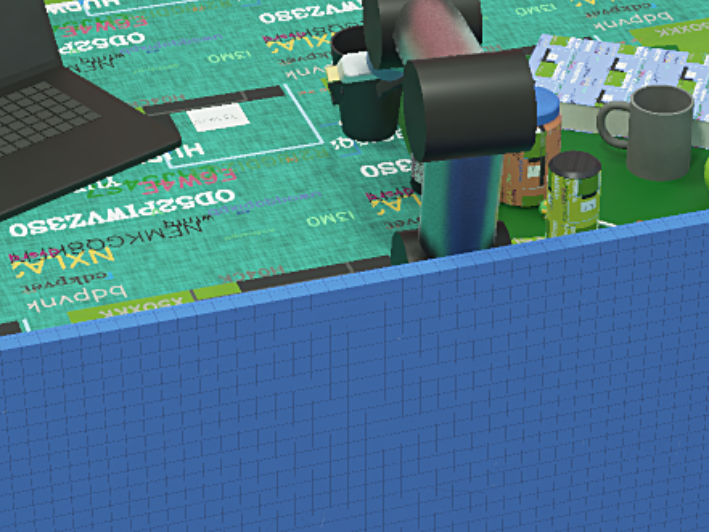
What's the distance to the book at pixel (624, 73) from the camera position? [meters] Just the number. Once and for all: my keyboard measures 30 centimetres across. 2.94
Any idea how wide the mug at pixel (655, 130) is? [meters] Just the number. 0.11
